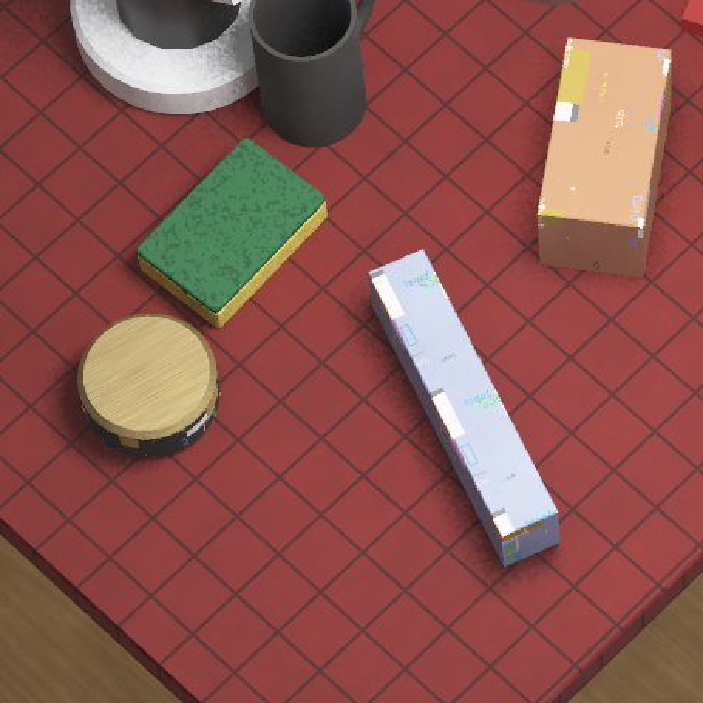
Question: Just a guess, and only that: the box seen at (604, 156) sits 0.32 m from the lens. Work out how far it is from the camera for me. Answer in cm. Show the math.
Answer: Actual size ≈ 14.1 cm
Edge pixels: (586, 269), (622, 44)
Size in the image = √((622 - 586)² + (269 - 44)²) = 228 px
Focal length ≈ 5140 px
Distance from the camera = focal length × actual size / size in the image = 5140 × 14.1 / 228 = 317.9 cm
